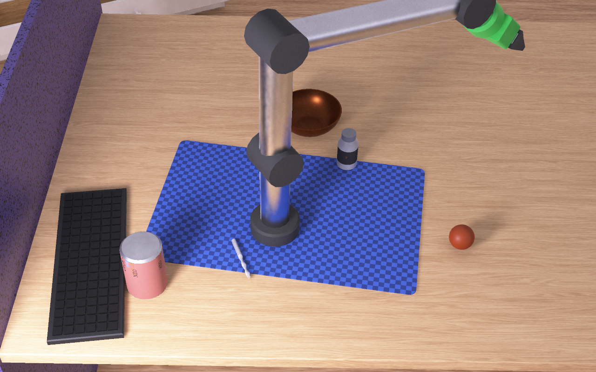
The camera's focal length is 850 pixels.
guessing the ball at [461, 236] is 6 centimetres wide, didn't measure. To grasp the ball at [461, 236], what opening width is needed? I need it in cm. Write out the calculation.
Depth ~ 160.2 cm
Endpoints: (449, 237), (474, 237)
Size in the image = 474 - 449 = 25 px
True size = depth * size in the image / focal length = 160.2 * 25 / 850 = 4.7 cm
